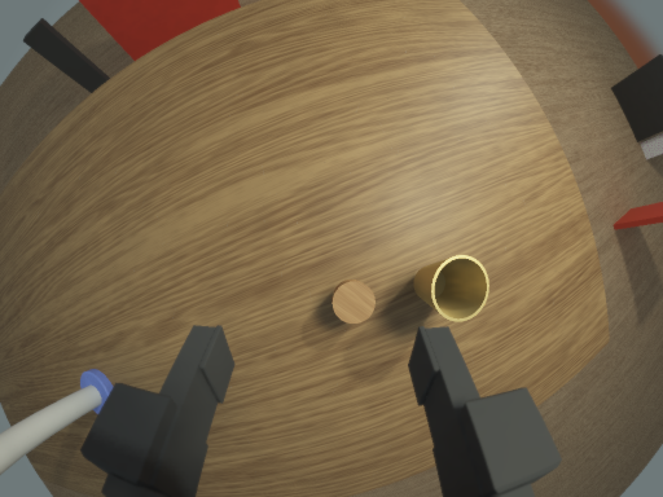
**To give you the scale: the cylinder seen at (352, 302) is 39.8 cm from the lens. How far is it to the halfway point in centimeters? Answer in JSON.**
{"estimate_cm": 19.9}

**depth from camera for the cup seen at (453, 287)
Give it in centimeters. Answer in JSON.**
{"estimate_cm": 42.1}

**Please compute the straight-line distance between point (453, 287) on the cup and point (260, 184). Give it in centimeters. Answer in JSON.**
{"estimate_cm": 37.8}

